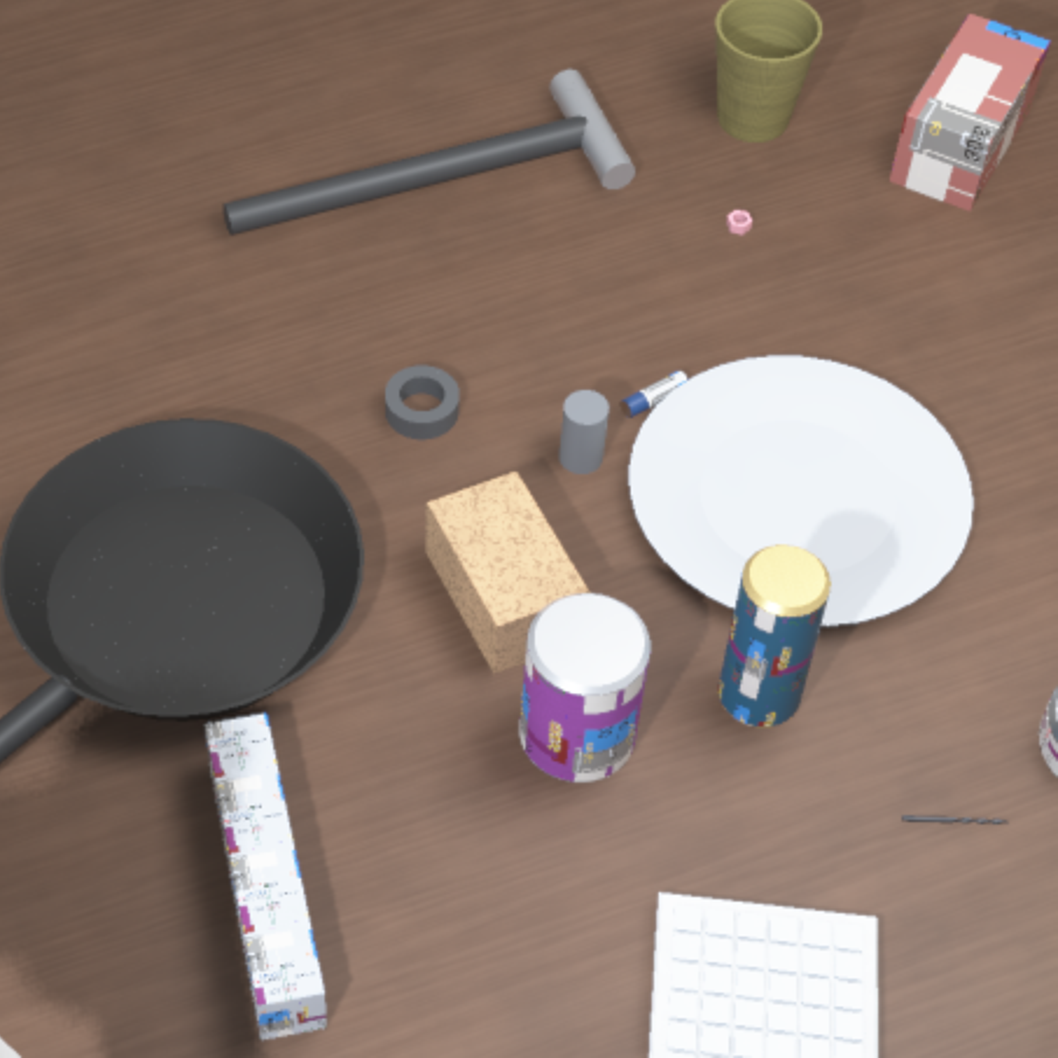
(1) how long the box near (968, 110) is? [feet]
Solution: 0.5
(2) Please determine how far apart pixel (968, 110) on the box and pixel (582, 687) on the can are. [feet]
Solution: 2
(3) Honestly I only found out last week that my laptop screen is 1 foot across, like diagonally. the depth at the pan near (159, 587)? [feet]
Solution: 5.1
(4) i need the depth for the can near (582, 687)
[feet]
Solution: 4.6
